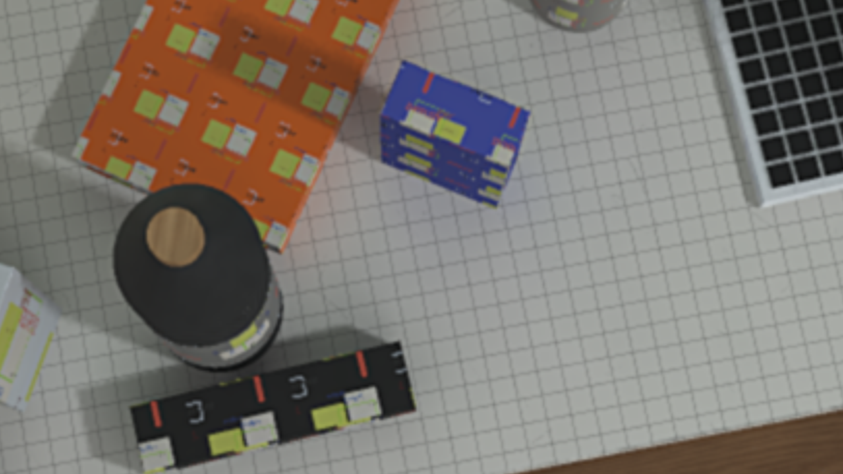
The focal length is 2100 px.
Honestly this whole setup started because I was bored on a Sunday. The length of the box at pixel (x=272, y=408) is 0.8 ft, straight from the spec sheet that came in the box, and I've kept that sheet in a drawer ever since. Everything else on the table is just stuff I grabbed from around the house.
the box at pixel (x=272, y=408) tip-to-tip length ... 0.8 ft
